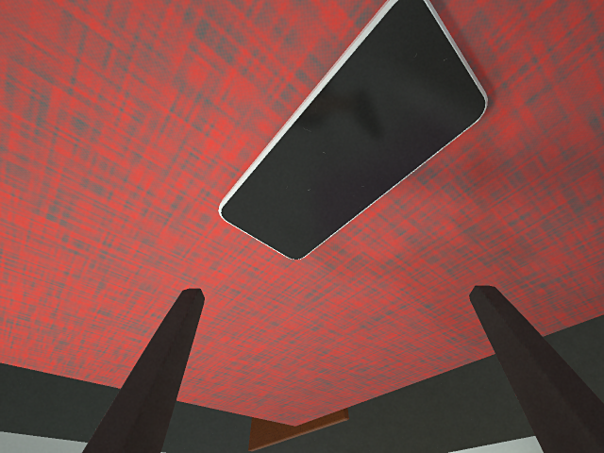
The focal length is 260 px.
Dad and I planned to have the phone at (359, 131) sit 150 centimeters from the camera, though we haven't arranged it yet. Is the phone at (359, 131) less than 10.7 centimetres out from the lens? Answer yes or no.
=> No.
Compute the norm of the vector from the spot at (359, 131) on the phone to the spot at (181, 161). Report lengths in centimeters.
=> Around 10.7 centimetres, point to point.
